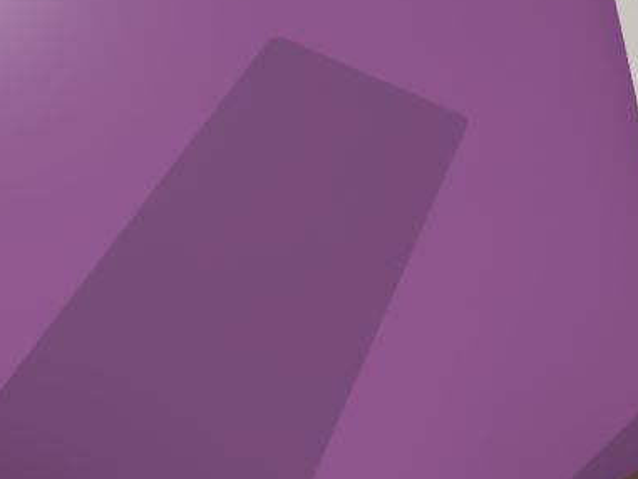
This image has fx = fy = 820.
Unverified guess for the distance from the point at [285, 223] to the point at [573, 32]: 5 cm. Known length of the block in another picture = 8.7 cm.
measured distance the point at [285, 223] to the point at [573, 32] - 6.7 cm
